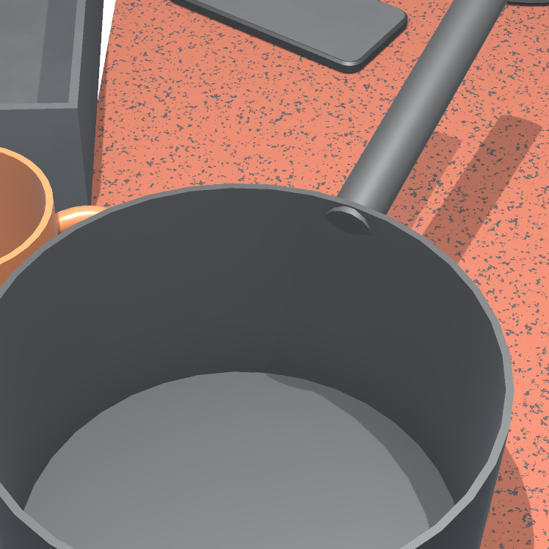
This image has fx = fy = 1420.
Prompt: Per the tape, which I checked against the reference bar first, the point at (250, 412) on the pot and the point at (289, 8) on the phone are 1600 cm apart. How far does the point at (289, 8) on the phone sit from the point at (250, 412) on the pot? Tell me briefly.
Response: I think there's been a mix-up: it looks like 31.7 cm, not 1600 cm.

